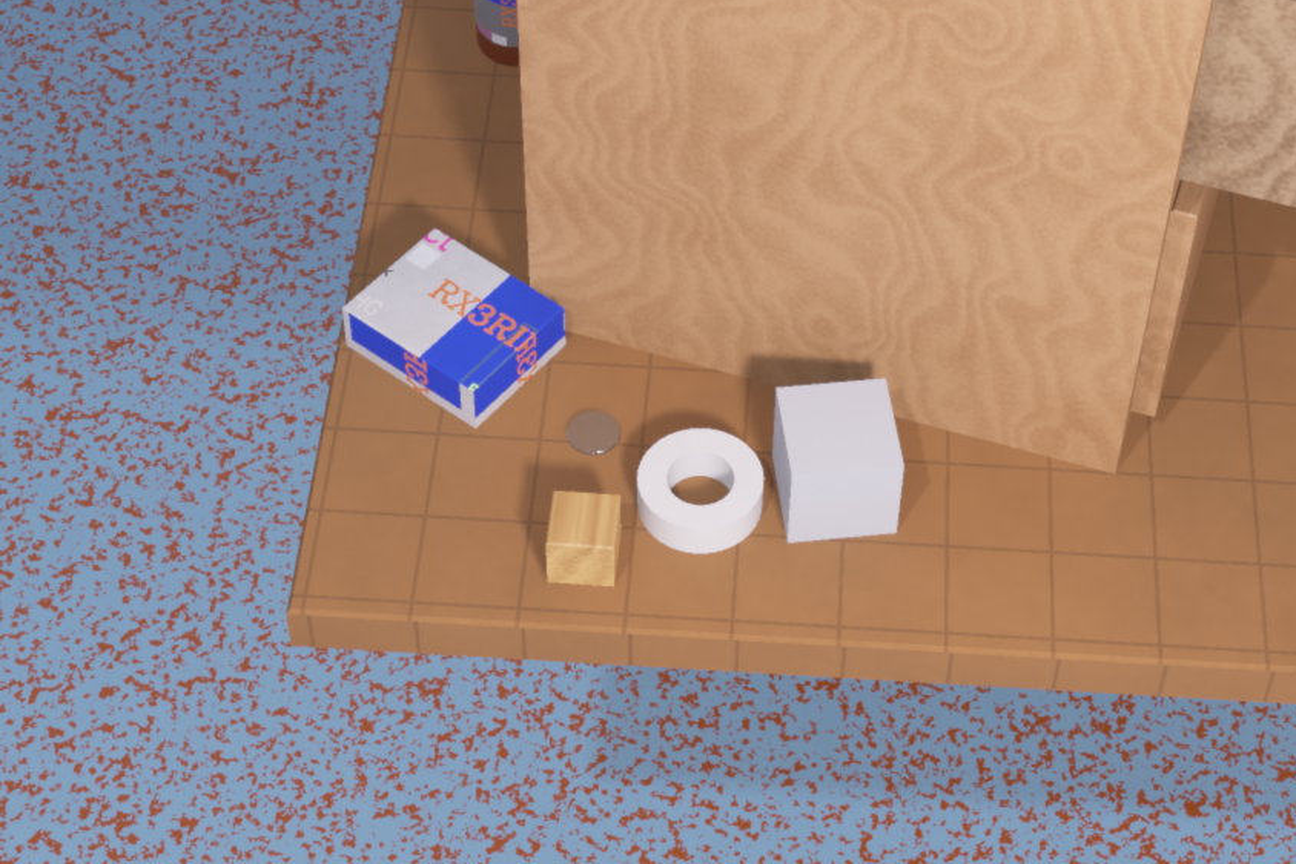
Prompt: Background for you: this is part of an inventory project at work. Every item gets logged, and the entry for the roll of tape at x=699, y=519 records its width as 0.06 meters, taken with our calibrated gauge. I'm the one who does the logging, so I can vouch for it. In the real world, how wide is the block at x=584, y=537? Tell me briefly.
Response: 0.03 meters

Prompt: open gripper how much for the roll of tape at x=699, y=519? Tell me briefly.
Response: From what you told me, 0.06 meters.

